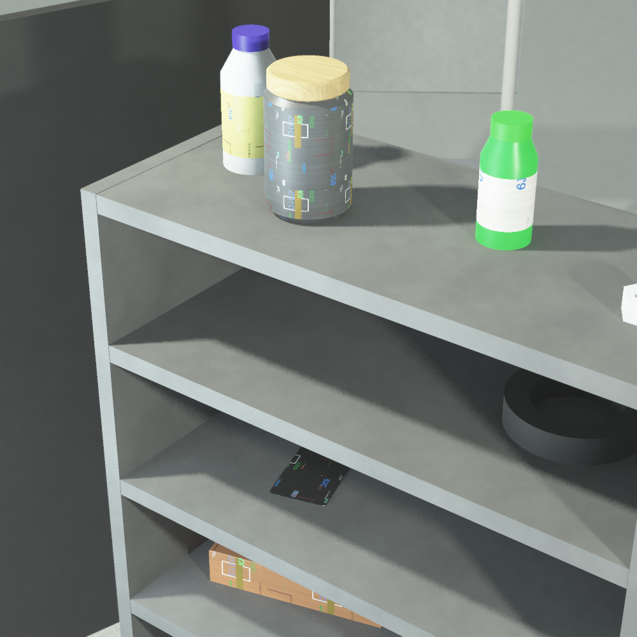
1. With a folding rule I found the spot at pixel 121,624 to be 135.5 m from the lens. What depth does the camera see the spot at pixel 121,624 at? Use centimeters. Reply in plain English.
That 135.5 m doesn't fit this picture. I'd estimate 135.5 cm.
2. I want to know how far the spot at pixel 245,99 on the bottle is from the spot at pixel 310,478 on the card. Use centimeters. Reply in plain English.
About 35.3 cm apart.
